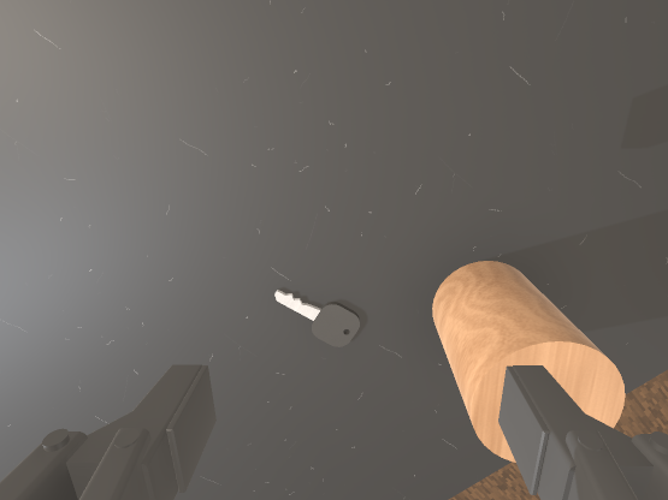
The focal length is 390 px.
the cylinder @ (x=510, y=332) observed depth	0.157 m
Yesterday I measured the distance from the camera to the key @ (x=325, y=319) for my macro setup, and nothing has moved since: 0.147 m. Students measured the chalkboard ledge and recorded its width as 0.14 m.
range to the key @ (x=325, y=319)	0.147 m
